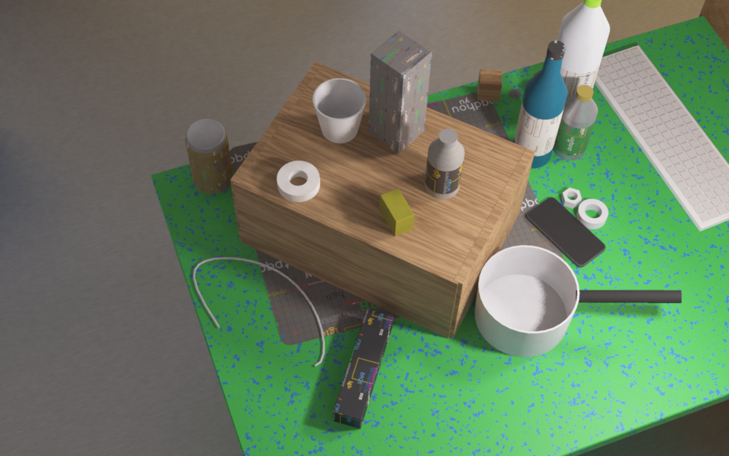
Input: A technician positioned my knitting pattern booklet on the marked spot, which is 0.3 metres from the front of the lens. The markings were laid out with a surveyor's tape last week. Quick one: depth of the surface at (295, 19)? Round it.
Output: 3.2 metres
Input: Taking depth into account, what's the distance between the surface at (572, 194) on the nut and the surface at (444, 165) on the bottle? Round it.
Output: 0.4 metres
